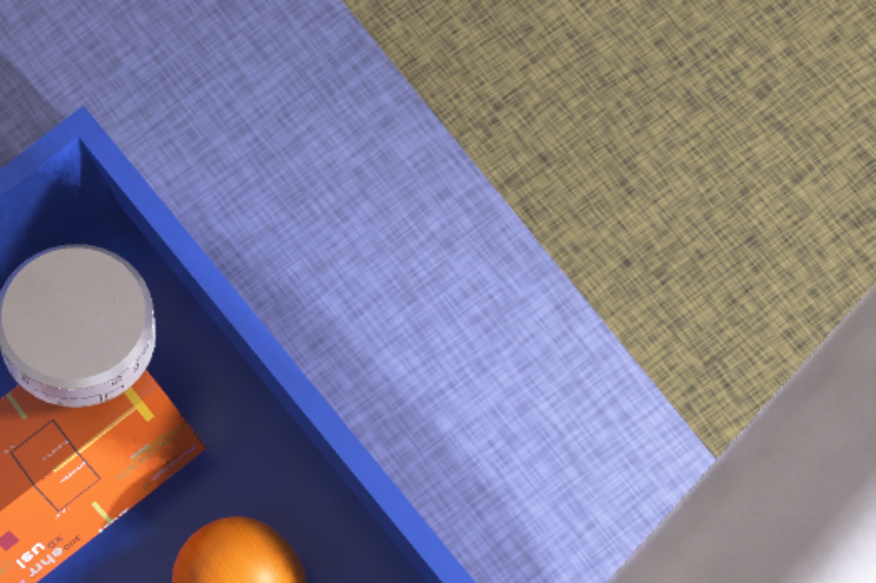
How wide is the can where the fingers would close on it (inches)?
3.3in
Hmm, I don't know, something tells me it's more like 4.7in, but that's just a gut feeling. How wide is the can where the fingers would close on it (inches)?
3.3in
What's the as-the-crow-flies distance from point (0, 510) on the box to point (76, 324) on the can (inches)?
4.3in
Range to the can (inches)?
44.1in
